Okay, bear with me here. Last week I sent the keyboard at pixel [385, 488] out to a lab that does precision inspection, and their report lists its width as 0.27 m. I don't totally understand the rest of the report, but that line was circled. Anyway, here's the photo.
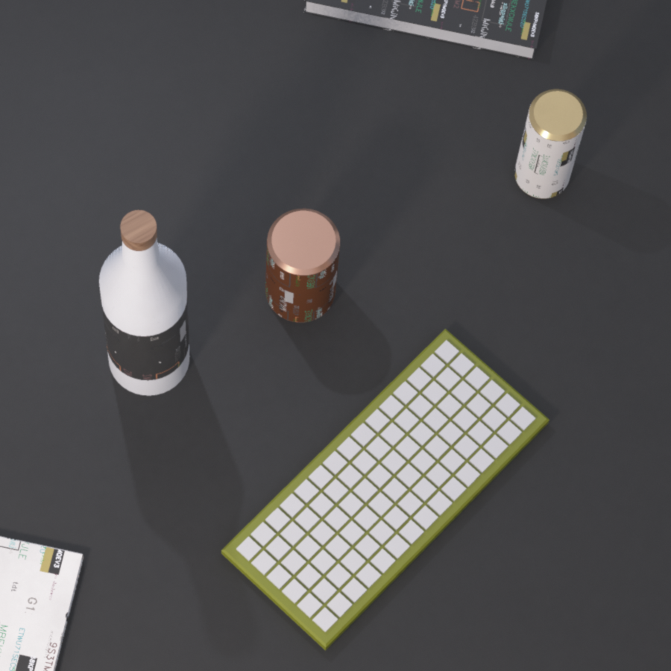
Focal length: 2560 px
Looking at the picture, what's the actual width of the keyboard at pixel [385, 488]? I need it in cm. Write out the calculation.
True size = 27.0 cm (your figure)
Answer: 27.0 cm
